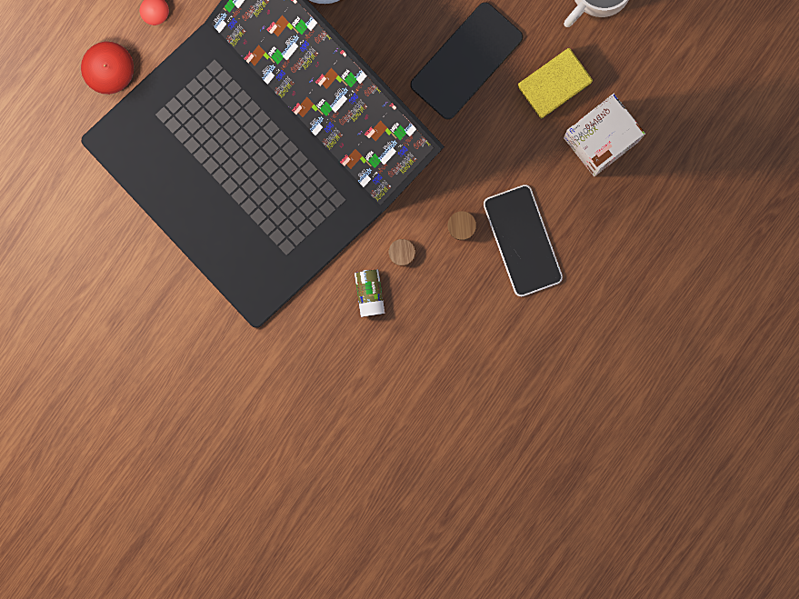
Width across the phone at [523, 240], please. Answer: Approximately 0.07 meters.
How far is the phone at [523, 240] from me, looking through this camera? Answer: Approximately 5.35 meters.
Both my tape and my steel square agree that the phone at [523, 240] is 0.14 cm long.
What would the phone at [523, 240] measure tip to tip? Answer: About 0.14 meters, going by the photo. Is 0.14 cm a typo?
